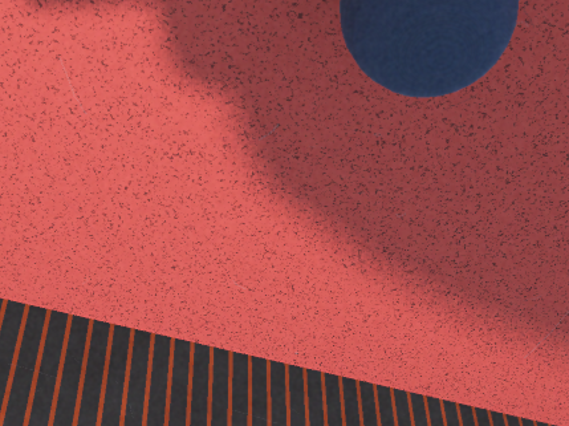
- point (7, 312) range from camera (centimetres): 73
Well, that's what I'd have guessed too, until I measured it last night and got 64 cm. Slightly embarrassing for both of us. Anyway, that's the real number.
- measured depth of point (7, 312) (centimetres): 64
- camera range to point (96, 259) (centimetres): 35
